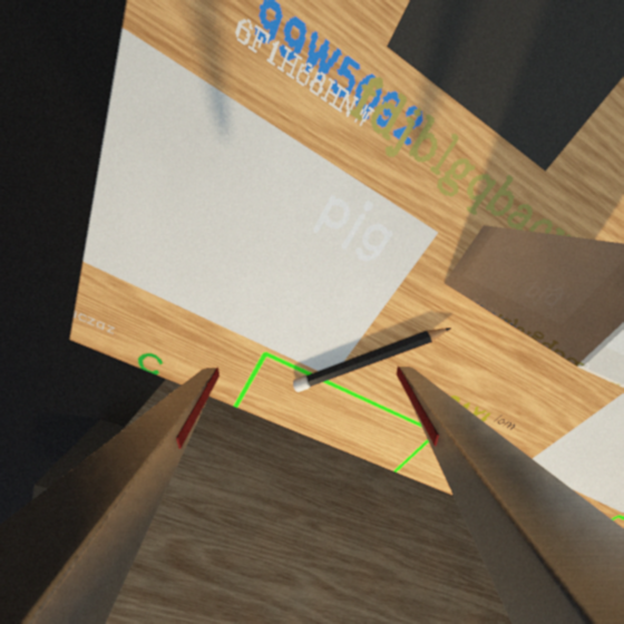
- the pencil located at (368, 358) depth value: 16.7 centimeters
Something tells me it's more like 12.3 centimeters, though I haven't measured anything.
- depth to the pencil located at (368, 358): 16.7 centimeters
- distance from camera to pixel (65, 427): 120.1 centimeters
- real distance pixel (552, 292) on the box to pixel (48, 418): 181.3 centimeters
